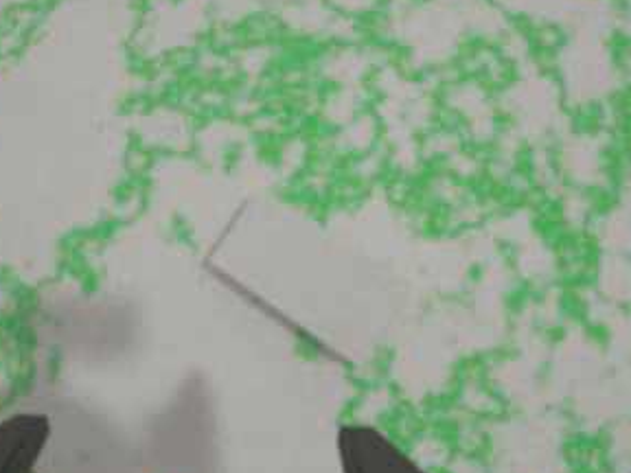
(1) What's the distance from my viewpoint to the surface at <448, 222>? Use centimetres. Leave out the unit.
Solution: 23.4
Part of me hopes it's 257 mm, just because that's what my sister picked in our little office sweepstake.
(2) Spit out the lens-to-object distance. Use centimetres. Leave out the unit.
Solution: 23.4
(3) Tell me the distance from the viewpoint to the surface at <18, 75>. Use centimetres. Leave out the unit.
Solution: 30.8
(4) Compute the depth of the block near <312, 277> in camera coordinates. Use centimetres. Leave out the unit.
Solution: 21.9
